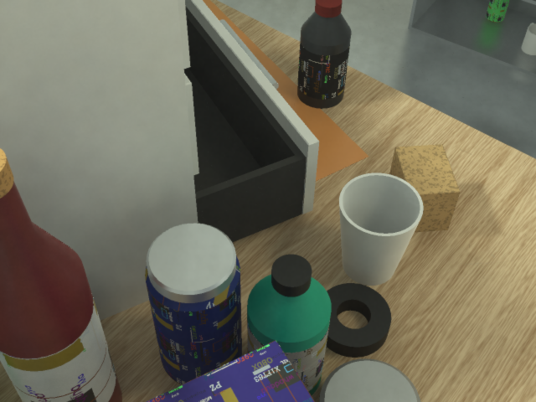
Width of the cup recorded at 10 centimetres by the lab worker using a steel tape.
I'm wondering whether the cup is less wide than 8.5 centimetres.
No.
